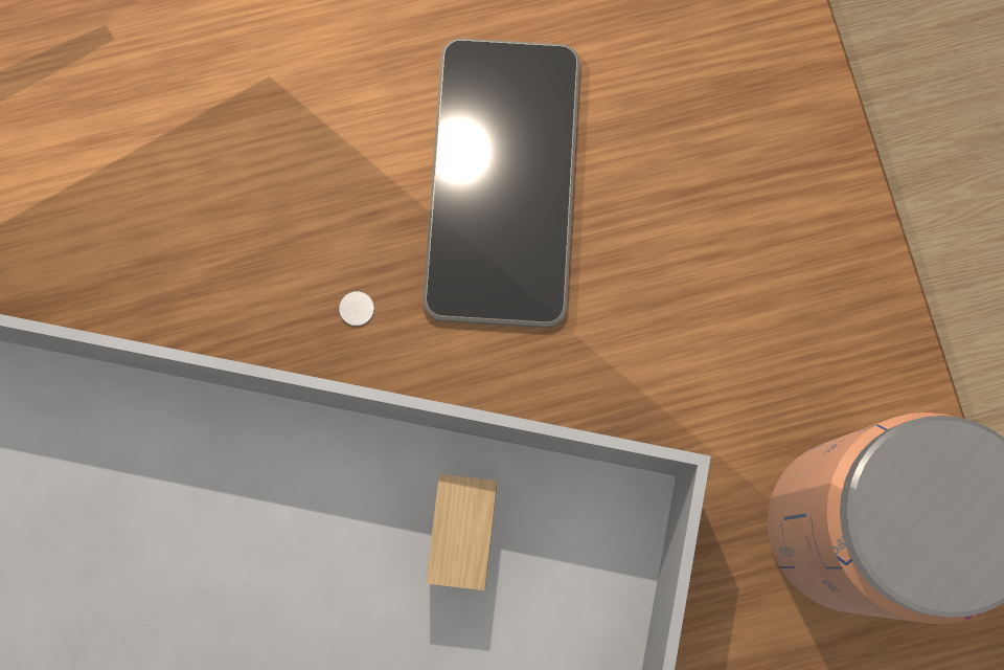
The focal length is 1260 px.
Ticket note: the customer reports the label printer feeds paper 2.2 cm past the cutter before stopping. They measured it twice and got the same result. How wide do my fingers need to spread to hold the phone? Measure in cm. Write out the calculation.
Distance from the camera ~ 65.9 cm
Edges: (432, 178), (572, 187)
Size in pixels = sqrt((572 - 432)**2 + (187 - 178)**2) = 140 px
Actual size = distance from the camera * size in pixels / focal length = 65.9 * 140 / 1260 = 7.3 cm
